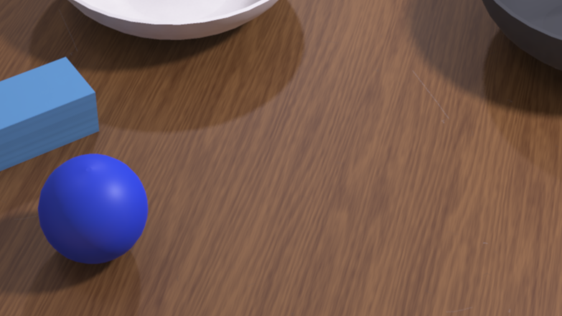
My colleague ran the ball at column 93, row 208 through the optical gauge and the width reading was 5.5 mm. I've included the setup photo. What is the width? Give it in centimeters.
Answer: It looks closer to 5.5 centimetres, so I'd double-check that 5.5 mm.
